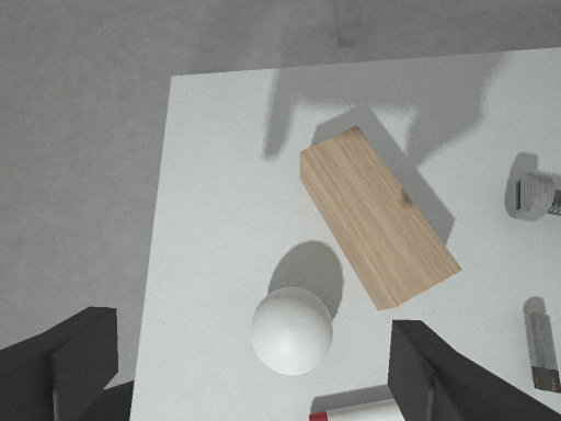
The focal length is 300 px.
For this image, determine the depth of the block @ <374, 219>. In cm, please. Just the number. 21.6
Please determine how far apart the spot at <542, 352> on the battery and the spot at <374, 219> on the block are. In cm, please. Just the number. 14.8
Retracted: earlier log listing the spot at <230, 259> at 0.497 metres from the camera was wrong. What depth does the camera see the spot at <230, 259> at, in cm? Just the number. 26.2
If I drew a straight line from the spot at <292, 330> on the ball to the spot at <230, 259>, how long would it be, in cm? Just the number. 9.6
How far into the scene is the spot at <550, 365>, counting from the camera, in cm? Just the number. 20.7
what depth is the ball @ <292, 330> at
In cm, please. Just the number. 18.6
